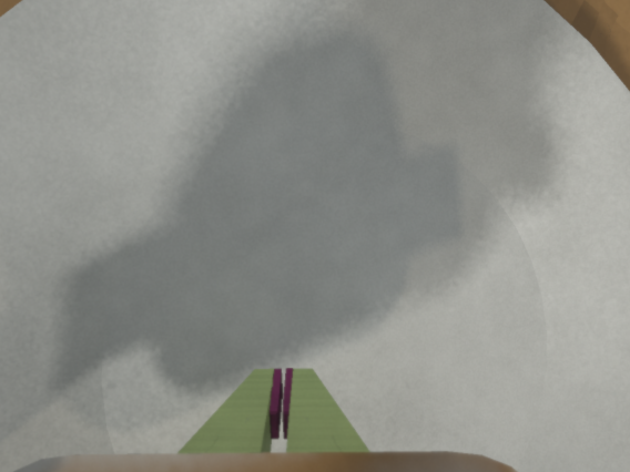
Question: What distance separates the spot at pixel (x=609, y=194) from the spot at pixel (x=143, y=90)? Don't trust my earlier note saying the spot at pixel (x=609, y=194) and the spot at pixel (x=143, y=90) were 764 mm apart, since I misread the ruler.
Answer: 162 mm

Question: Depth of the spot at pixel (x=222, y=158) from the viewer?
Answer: 146 mm

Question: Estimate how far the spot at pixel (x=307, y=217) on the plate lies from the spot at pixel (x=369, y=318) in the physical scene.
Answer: 39 mm

